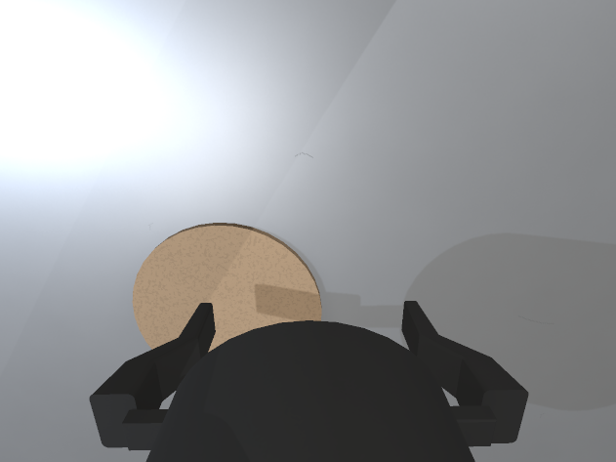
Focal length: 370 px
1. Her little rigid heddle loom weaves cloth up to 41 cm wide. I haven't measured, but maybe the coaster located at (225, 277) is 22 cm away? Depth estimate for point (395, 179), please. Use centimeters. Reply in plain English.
Somewhere near 17.3 cm.
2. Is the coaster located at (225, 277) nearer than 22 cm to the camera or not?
Yep.
